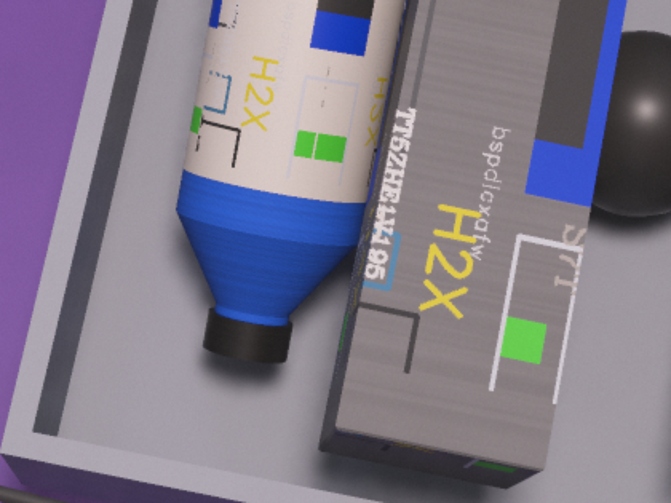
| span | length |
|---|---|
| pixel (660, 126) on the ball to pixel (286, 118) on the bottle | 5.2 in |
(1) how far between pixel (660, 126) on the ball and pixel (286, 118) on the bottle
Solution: 5.2 in
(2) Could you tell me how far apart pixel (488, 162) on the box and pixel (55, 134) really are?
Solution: Roughly 7.8 in
